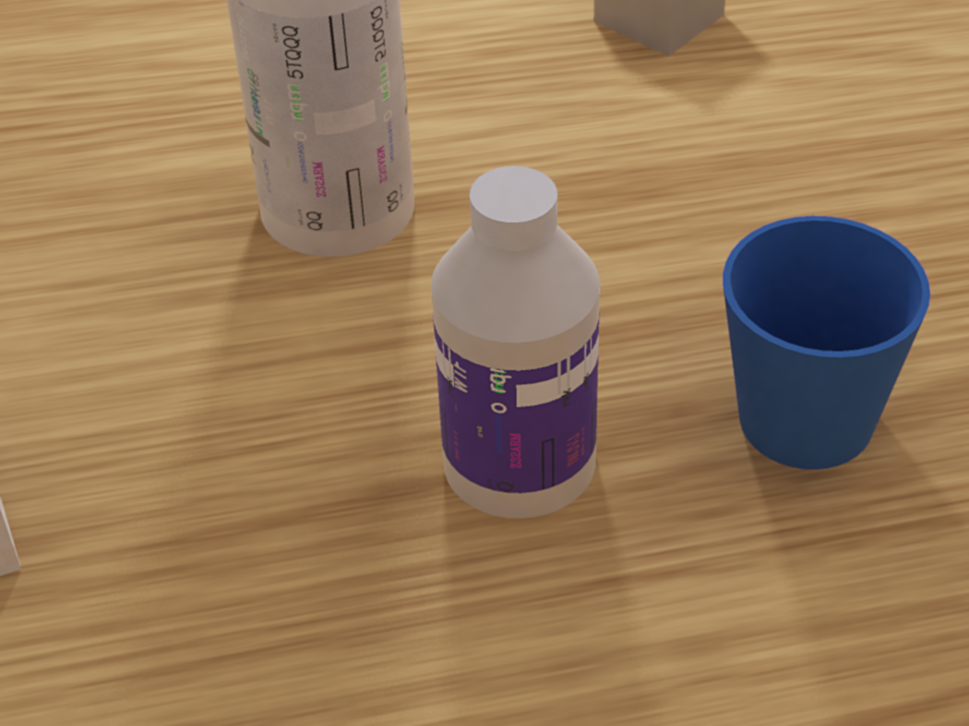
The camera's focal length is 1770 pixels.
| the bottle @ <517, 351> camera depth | 62 cm |
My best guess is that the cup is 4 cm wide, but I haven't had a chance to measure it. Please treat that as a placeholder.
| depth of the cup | 73 cm |
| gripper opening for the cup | 7 cm |
